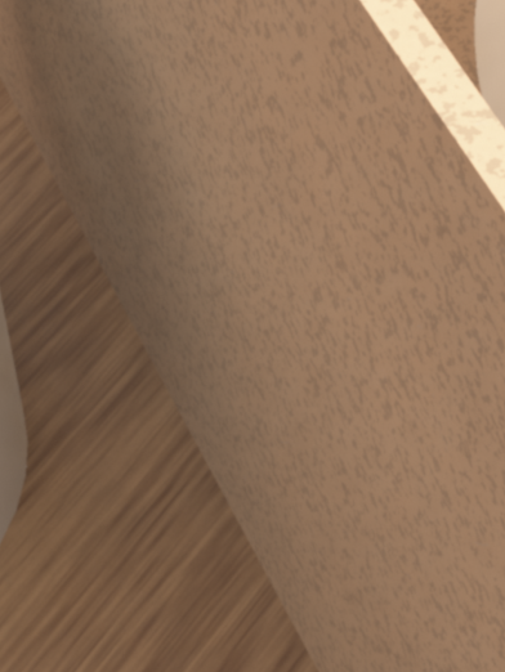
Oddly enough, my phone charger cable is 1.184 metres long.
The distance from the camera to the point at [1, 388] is 0.378 metres.
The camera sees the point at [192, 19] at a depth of 0.302 metres.
